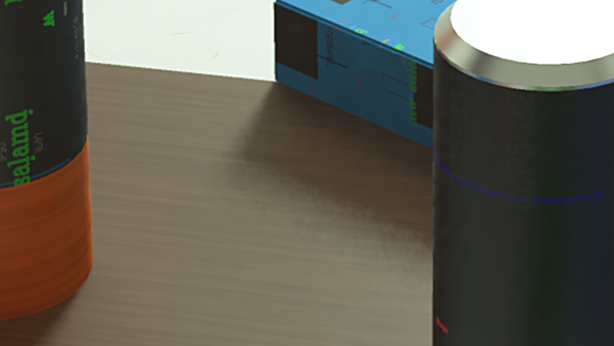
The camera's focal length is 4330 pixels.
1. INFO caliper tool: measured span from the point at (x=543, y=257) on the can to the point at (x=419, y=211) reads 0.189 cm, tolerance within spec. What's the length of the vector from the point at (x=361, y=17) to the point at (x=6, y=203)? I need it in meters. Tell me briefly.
Around 0.152 meters, point to point.
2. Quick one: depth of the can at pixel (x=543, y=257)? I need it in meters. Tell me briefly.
Looks like 1.01 meters.
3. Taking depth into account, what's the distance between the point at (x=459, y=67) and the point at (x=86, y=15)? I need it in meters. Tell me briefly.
About 0.322 meters.
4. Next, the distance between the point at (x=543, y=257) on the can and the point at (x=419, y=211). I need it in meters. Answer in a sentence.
It looks closer to 0.189 meters, so I'd double-check that 0.189 cm.
